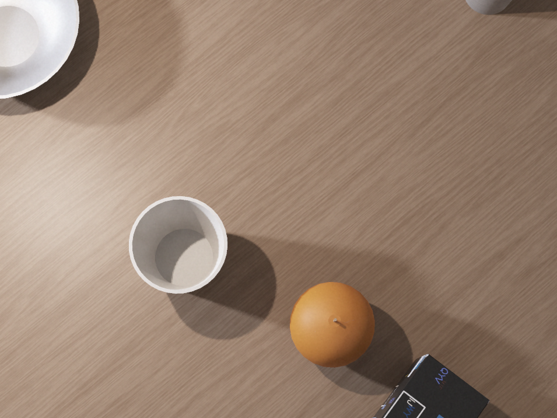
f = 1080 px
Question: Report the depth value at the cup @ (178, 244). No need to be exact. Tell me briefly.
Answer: The cup @ (178, 244) sits 40 inches from the camera.

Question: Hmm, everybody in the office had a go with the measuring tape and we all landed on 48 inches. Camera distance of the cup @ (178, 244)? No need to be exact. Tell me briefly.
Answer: The depth of the cup @ (178, 244) is 48 inches.

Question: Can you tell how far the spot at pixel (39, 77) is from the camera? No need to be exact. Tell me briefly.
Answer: The distance between the lens and the spot at pixel (39, 77) is 49 inches.

